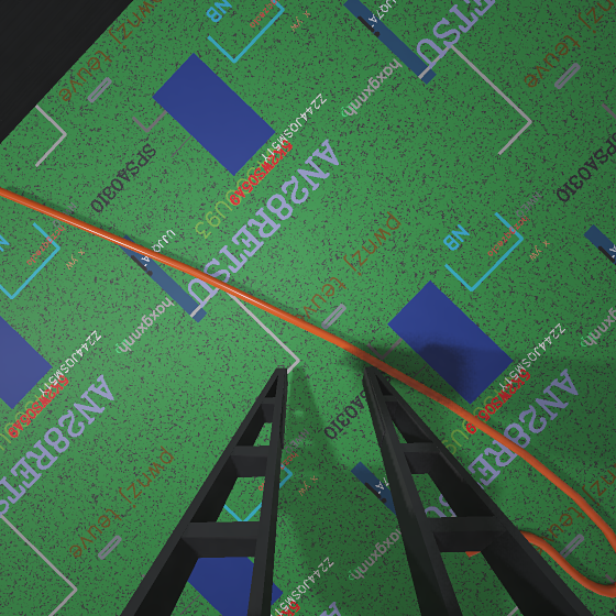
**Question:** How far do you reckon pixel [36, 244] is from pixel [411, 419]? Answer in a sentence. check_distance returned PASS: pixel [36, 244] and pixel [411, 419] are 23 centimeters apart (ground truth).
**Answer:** That's given as 23 centimeters.

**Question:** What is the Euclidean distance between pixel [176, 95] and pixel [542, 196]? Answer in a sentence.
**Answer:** I get 22.8 centimeters.

